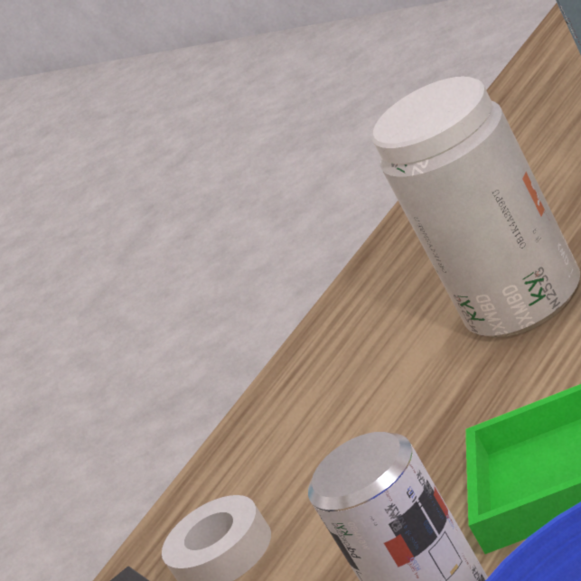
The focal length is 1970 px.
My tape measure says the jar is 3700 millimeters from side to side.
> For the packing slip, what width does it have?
Roughly 78 millimeters. The 3700 millimeters figure must have the wrong number or unit.
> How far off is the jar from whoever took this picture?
1157 millimeters
